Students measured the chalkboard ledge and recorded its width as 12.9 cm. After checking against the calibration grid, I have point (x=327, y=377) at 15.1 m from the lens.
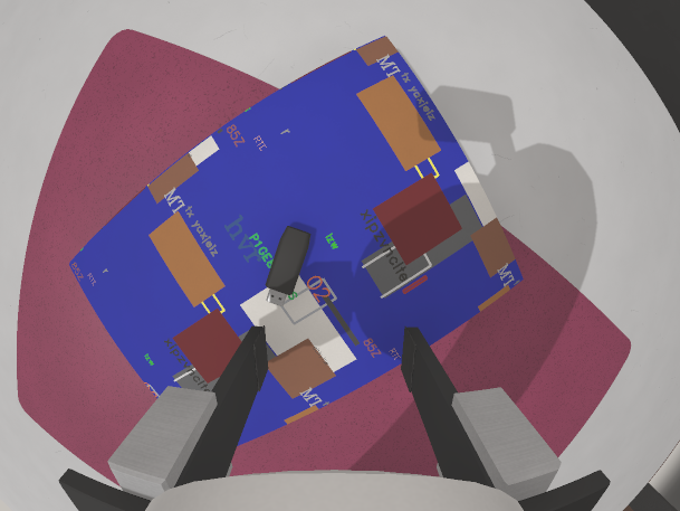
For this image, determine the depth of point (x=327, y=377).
It looks closer to 15.1 cm, so I'd double-check that 15.1 m.

